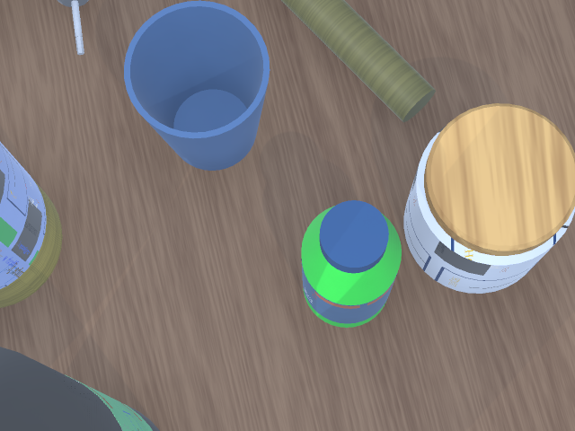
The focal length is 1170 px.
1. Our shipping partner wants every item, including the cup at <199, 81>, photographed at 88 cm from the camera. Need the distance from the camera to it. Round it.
64 cm.
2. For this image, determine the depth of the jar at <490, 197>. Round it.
53 cm.
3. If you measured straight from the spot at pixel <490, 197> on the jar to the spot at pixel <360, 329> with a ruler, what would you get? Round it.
13 cm.
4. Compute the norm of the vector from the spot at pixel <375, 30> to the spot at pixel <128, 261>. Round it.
19 cm.
